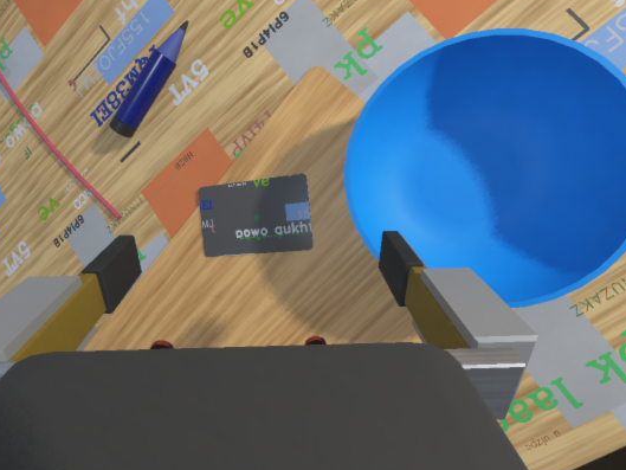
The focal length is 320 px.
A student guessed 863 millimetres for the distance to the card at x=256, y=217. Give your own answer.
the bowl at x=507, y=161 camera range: 195 millimetres.
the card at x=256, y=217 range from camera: 234 millimetres.
